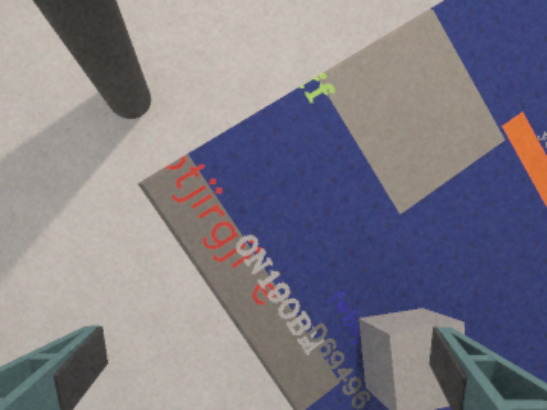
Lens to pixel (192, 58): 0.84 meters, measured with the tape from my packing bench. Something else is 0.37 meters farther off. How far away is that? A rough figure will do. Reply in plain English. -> Going by the figure you gave, it's 1.21 meters.
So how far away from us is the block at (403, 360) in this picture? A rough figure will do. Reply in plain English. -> It's 0.15 meters away.
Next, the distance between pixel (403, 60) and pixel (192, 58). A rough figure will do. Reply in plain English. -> I get 0.71 meters.
